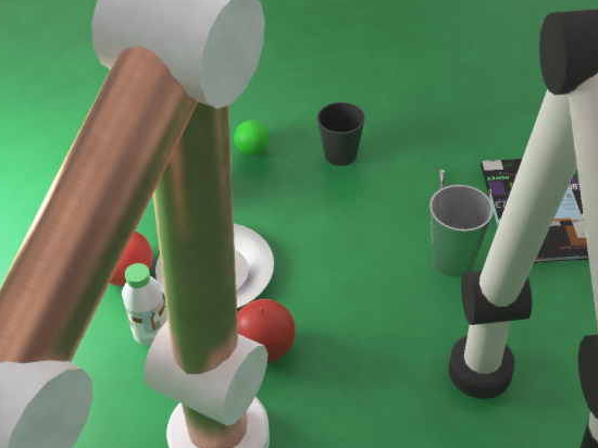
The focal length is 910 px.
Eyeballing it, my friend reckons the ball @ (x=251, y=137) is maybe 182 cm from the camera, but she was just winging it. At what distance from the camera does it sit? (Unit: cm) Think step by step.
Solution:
Actual size ≈ 5.3 cm
Edges: (239, 125), (263, 149)
Size in the image = √((263 - 239)² + (149 - 125)²) = 34 px
Distance from the camera = focal length × actual size / size in the image = 910 × 5.3 / 34 = 141.9 cm
